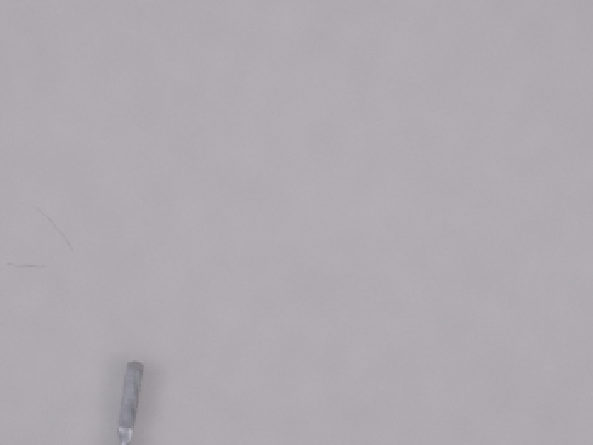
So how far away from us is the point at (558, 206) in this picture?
19.6 centimetres
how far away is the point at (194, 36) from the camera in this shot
19.4 centimetres
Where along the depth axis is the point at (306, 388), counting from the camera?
22.6 centimetres
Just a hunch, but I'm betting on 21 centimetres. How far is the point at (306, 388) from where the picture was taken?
22.6 centimetres
